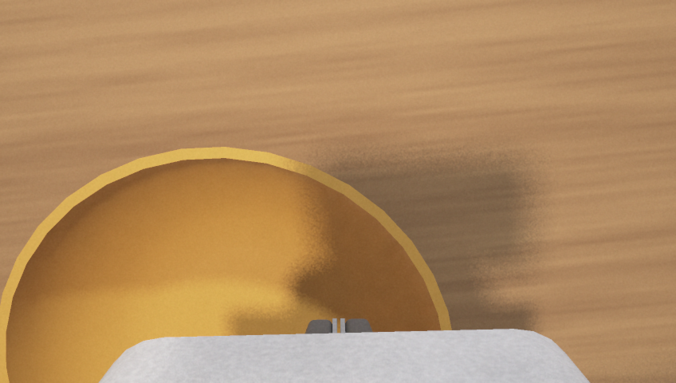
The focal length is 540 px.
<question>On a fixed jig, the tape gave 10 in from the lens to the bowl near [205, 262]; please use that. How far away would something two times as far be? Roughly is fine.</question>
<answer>20 in.</answer>
